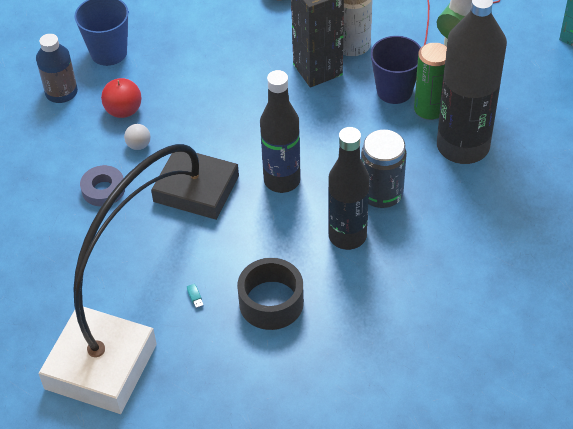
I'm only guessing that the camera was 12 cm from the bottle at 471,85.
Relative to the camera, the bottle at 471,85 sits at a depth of 183 cm.
